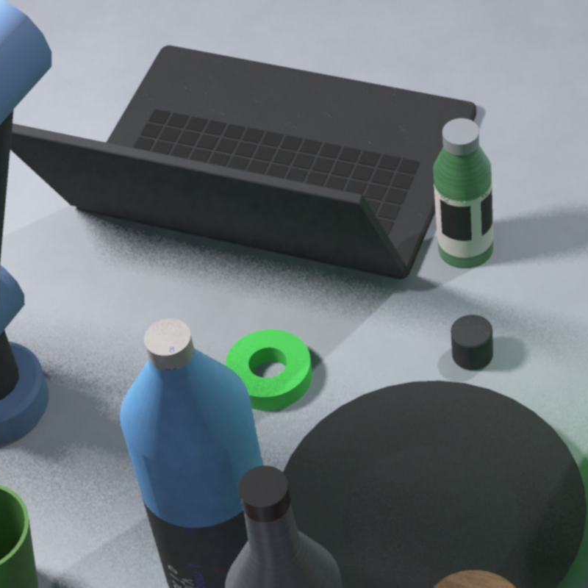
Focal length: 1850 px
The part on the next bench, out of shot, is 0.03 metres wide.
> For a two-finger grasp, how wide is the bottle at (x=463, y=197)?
Around 0.05 metres, I'd say.
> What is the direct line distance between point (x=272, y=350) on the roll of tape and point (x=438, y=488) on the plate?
~0.19 metres
